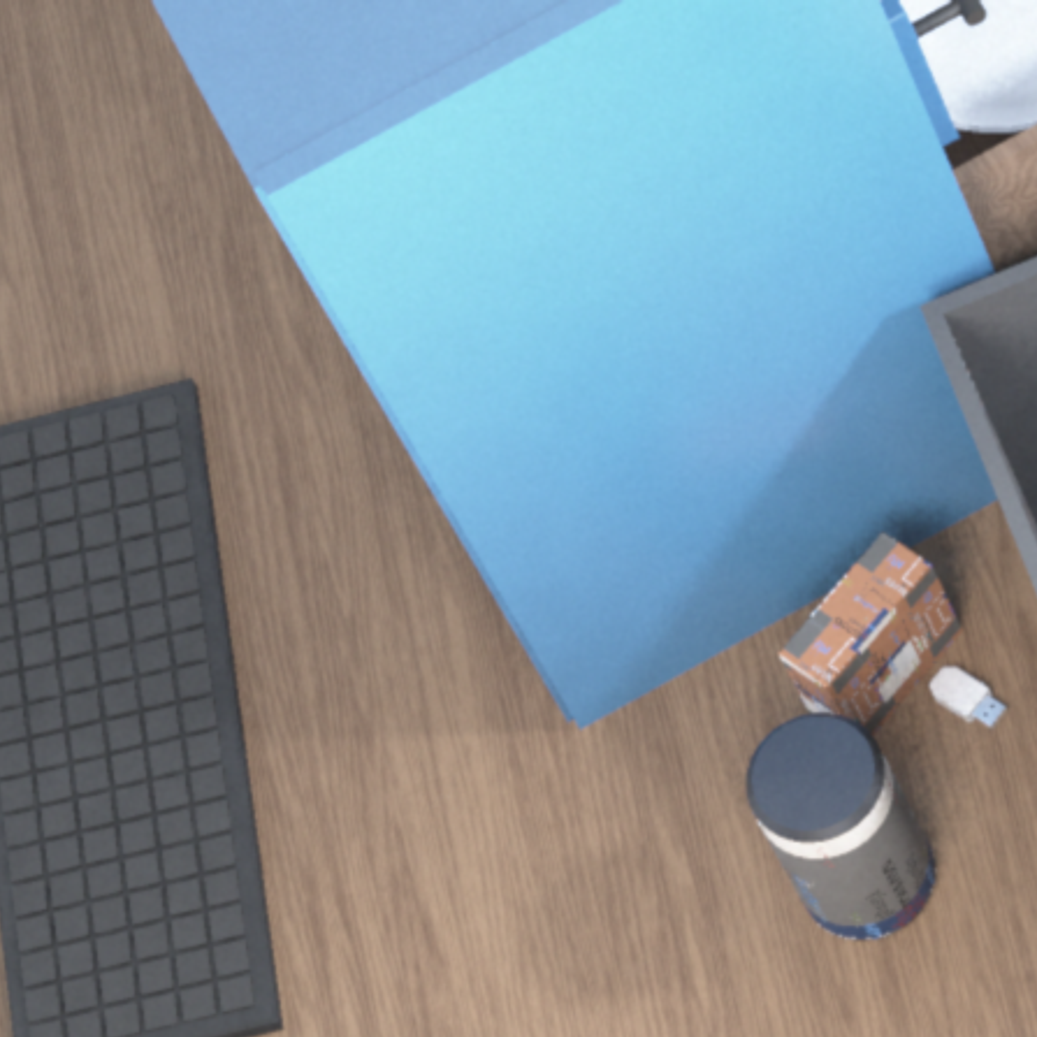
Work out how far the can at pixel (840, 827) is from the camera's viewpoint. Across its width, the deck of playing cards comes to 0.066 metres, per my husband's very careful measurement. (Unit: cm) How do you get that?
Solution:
Actual span: about 6.4 cm
Edge pixels: (779, 858), (903, 795)
Span in pixels = sqrt((903 - 779)^2 + (858 - 795)^2) = 139 px
Focal length: about 7960 px
Distance from the camera = focal length * actual span / span in pixels = 7960 * 6.4 / 139 = 366.5 cm
